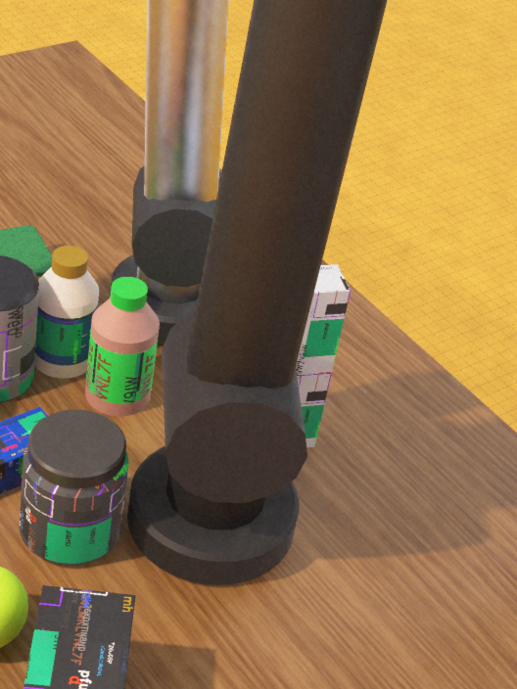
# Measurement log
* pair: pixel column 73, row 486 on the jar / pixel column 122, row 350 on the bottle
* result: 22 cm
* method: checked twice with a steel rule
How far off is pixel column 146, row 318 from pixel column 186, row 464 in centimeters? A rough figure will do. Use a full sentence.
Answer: The direct distance between pixel column 186, row 464 and pixel column 146, row 318 works out to 25 cm.
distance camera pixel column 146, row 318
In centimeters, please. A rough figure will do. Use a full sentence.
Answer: The scene depth at pixel column 146, row 318 is 149 cm.
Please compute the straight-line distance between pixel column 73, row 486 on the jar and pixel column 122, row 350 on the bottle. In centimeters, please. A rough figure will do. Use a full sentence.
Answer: Measured in 3D, the distance from pixel column 73, row 486 on the jar to pixel column 122, row 350 on the bottle is 22 cm.
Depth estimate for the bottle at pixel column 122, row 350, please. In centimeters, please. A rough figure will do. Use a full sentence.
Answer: Relative to the camera, the bottle at pixel column 122, row 350 sits at a depth of 149 cm.
